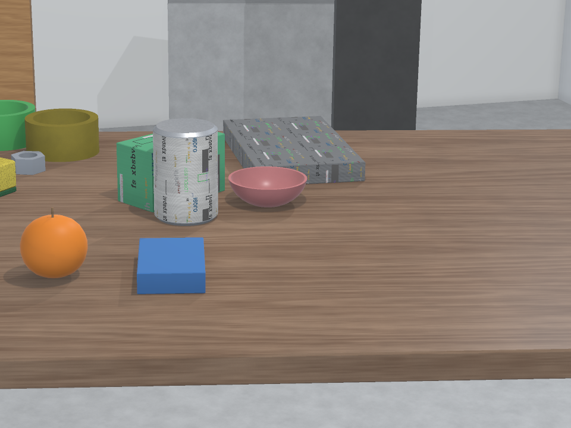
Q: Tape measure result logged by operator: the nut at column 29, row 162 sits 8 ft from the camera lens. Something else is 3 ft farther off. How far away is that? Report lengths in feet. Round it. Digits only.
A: 11
